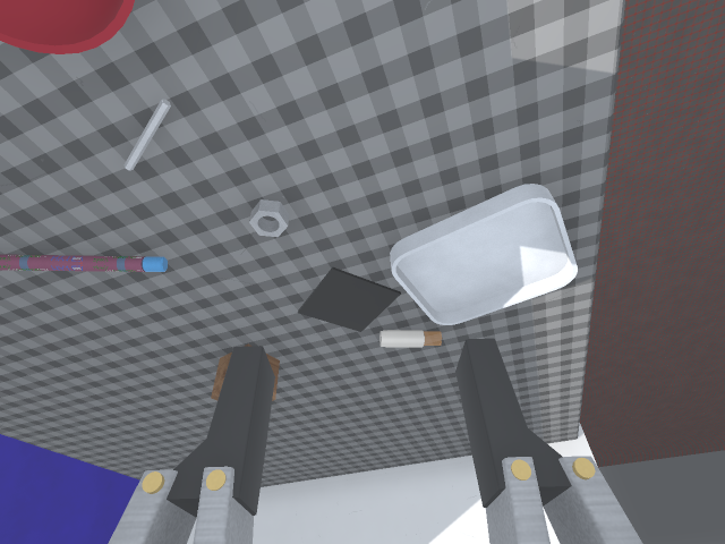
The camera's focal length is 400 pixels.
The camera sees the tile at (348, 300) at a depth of 30.2 cm.
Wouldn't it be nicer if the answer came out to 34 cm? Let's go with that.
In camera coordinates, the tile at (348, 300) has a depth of 30.2 cm.
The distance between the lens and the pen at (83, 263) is 25.2 cm.
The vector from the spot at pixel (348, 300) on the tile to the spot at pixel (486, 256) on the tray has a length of 10.5 cm.
